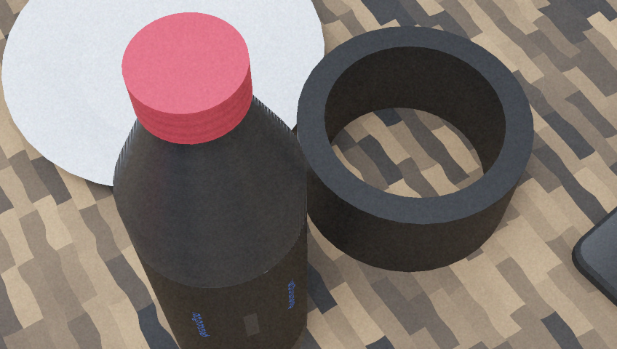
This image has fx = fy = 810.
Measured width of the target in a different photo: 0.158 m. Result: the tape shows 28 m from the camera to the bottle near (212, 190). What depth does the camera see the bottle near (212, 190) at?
That 28 m doesn't fit this picture. I'd estimate 0.208 m.

